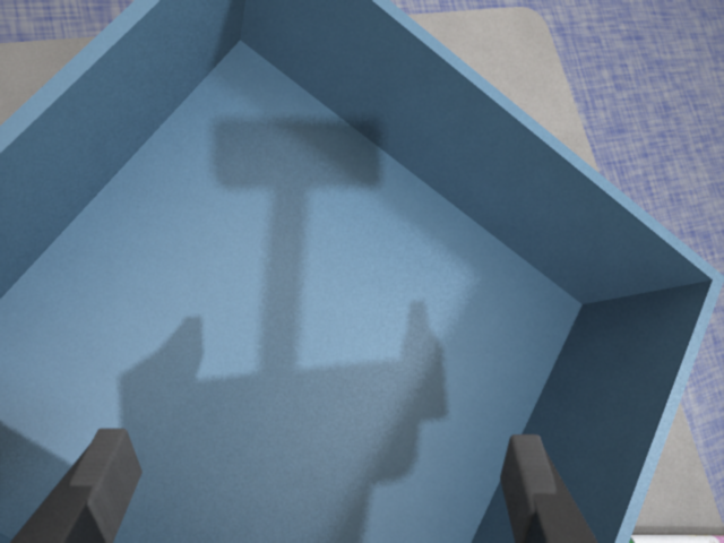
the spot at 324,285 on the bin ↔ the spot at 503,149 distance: 3.6 inches
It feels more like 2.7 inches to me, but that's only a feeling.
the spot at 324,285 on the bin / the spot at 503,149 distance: 3.6 inches
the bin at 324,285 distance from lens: 8.8 inches
